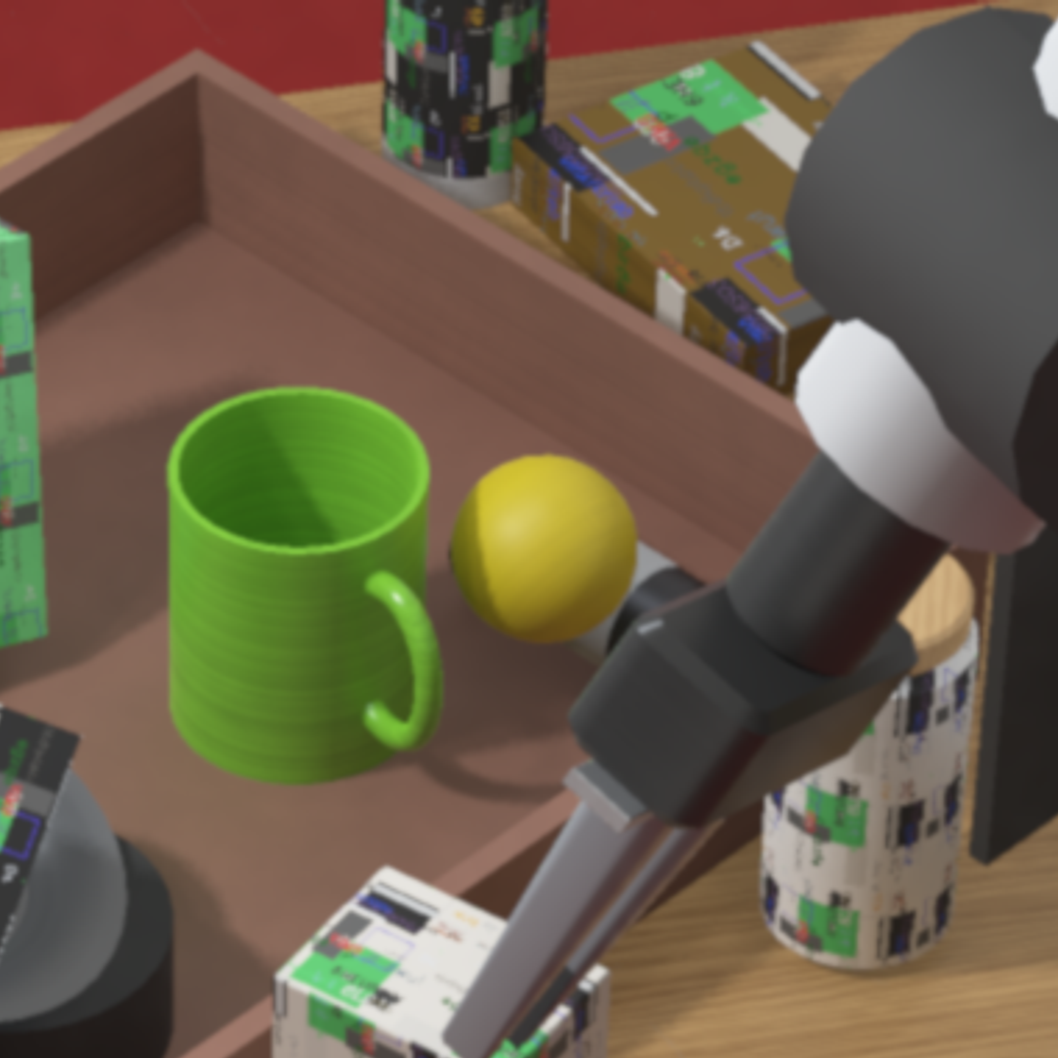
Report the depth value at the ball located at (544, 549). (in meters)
2.72 m
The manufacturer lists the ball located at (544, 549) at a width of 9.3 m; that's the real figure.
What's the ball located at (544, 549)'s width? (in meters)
9.3 m can't be right. It looks like about 0.06 m.
